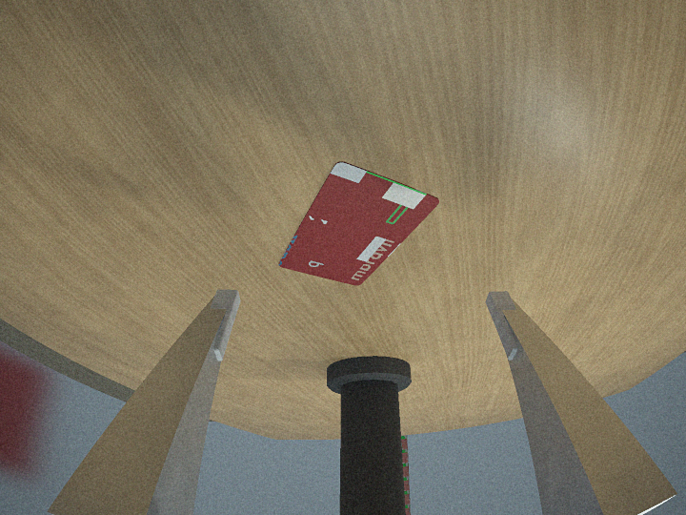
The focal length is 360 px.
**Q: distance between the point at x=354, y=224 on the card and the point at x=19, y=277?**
As the crow flies, the point at x=354, y=224 on the card to the point at x=19, y=277 is 0.299 meters.

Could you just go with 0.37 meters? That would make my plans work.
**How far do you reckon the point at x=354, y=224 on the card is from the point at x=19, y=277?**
Going straight from the point at x=354, y=224 on the card to the point at x=19, y=277 covers 0.299 meters.

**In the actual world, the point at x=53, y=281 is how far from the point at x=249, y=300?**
A string stretched from the point at x=53, y=281 to the point at x=249, y=300 would measure 0.176 meters.

